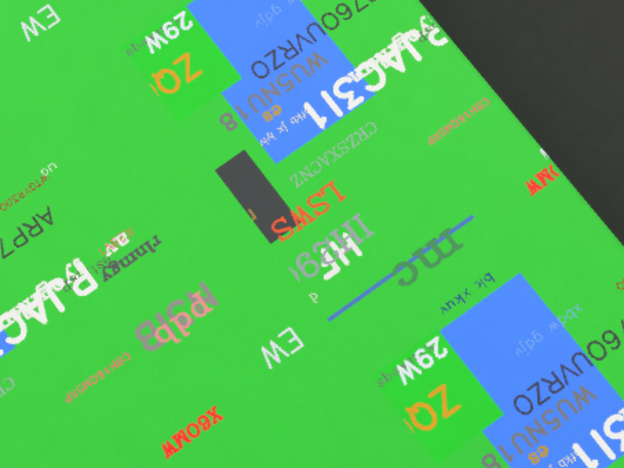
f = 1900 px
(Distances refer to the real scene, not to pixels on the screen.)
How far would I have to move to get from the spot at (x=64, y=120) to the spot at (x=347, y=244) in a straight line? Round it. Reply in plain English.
That's roughly 7 cm.

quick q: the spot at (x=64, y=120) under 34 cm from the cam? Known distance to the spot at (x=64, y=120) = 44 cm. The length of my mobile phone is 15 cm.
Nope

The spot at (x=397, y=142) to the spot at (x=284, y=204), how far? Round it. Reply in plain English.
3 cm

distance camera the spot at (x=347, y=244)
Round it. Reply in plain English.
Depth: 42 cm.

